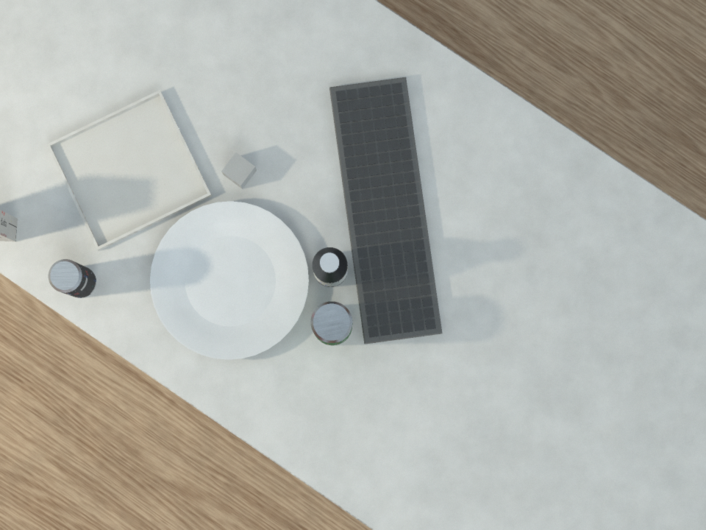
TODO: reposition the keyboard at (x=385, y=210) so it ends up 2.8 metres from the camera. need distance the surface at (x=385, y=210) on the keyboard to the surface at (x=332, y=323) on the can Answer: About 0.24 metres
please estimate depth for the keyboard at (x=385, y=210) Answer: About 2.31 metres
